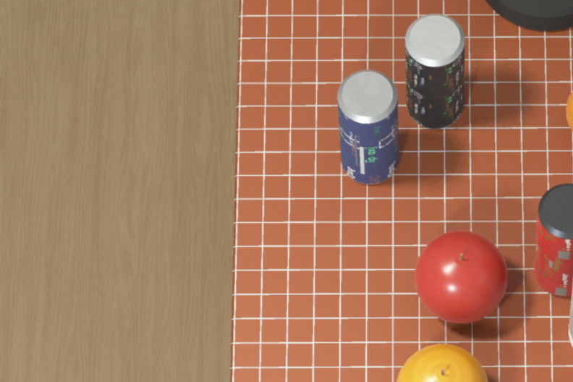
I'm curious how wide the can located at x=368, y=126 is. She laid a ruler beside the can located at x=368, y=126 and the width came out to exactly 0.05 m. 0.05 m
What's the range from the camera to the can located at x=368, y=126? ~2.92 m
